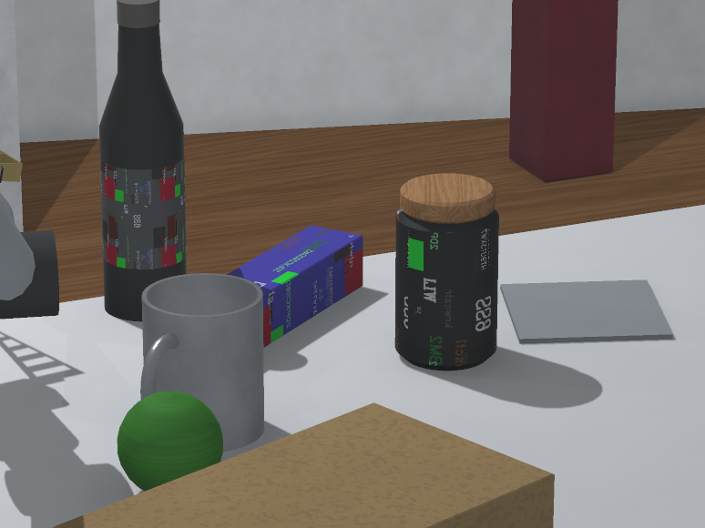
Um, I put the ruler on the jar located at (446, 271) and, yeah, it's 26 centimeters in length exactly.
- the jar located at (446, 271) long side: 26 centimeters
